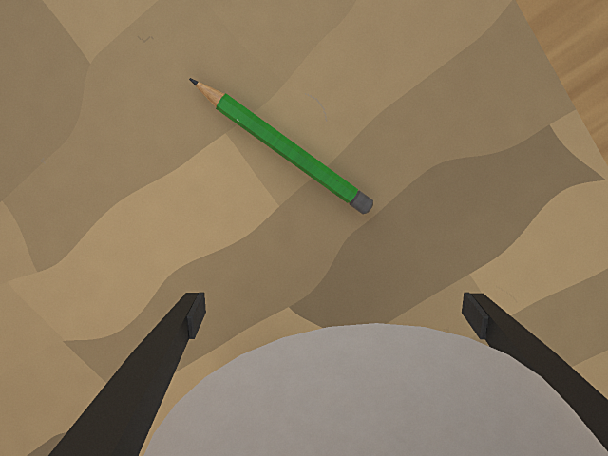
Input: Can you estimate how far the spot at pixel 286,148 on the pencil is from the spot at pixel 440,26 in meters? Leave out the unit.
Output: 0.074
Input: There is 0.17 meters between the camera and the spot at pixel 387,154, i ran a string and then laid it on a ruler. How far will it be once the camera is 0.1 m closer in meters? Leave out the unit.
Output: 0.07
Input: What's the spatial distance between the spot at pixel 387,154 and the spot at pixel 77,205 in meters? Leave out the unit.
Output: 0.127
